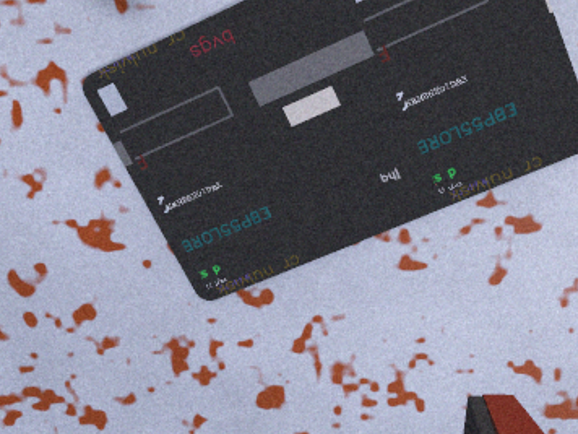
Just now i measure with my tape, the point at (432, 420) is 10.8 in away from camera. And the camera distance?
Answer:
10.8 in
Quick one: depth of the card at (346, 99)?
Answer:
9.2 in
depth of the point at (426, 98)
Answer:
9.2 in
